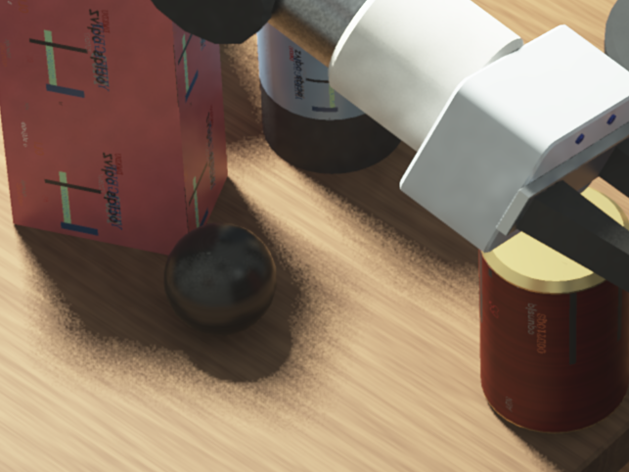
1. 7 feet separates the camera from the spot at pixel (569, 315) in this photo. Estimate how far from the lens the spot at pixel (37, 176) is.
7 feet.
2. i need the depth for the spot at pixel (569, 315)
7 feet.
